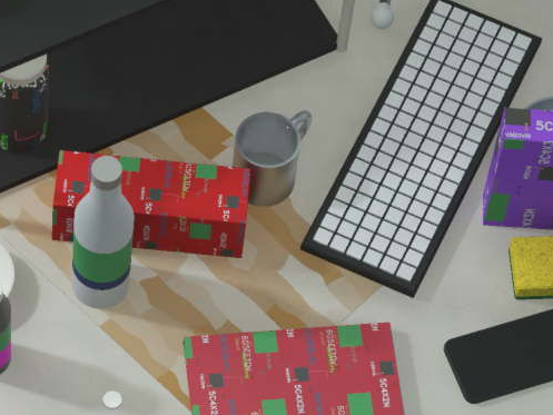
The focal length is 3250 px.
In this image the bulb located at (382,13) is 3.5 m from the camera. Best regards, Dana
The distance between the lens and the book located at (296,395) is 3.27 m.
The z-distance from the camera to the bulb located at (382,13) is 3.5 m.
